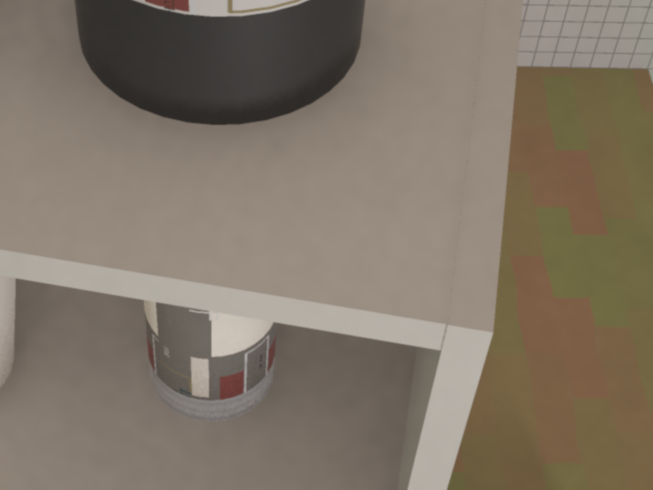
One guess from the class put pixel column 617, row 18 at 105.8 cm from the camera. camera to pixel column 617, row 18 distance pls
127.7 cm
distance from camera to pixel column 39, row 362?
47.9 cm
